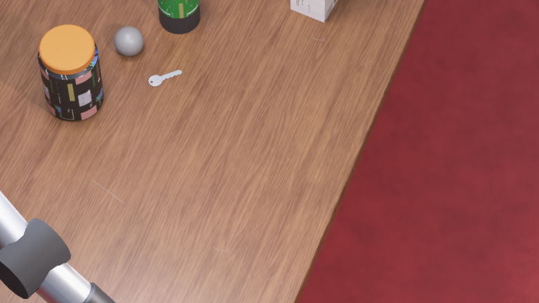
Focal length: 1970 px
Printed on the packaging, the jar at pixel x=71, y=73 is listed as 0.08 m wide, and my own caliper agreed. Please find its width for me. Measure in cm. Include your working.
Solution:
Actual size ≈ 8.0 cm (as stated)
There's nothing to calculate: the width is 8.0 cm.
